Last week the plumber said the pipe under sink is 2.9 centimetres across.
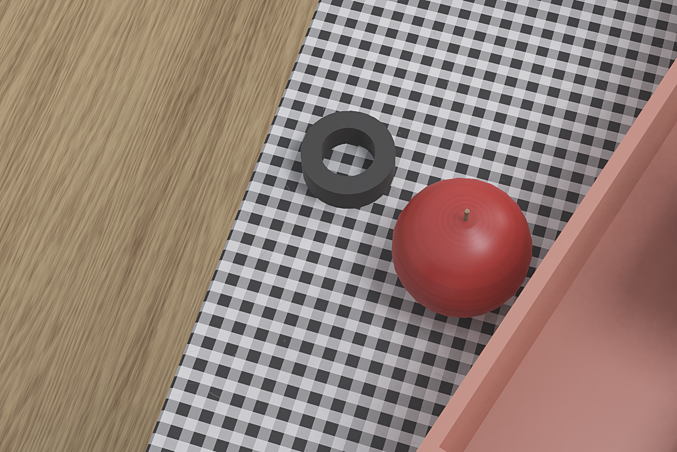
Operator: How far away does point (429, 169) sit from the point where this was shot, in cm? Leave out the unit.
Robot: 73.1
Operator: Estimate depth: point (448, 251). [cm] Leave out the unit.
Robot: 63.5
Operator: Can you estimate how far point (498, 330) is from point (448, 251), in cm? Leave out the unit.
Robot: 8.5
